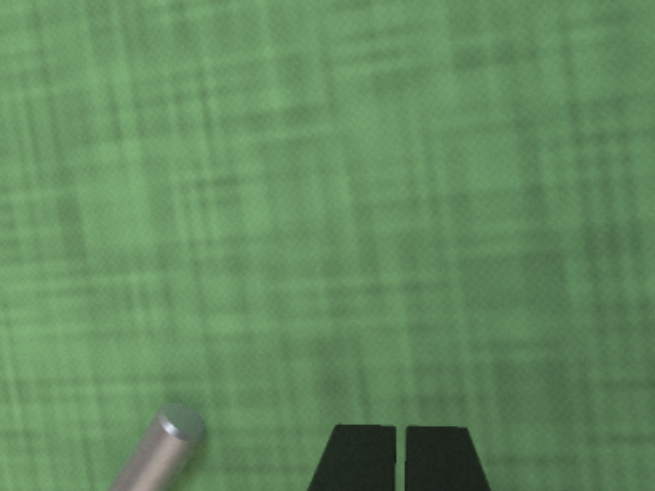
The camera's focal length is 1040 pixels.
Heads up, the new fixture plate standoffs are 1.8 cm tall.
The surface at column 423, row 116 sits 12 cm from the camera.
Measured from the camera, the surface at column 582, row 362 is 11.7 cm away.
